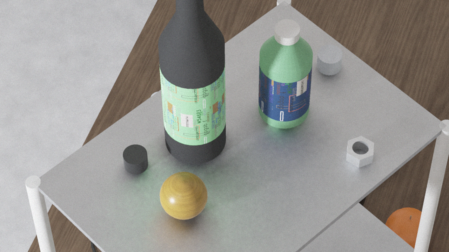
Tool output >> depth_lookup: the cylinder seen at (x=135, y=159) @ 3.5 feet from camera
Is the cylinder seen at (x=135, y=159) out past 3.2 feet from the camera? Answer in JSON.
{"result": true}
